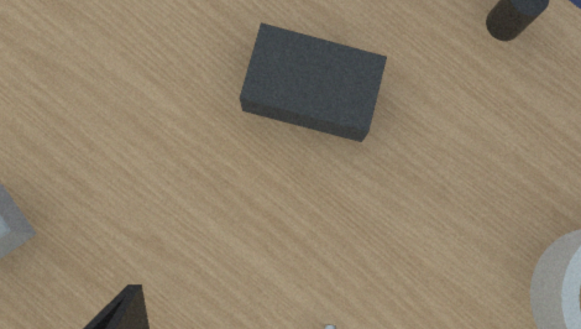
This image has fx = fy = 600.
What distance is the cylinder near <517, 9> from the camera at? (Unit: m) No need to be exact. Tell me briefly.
Around 0.39 m.
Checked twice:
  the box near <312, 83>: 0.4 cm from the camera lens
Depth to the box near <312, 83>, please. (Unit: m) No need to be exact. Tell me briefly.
0.4 cm can't be right. It looks like about 0.4 m.
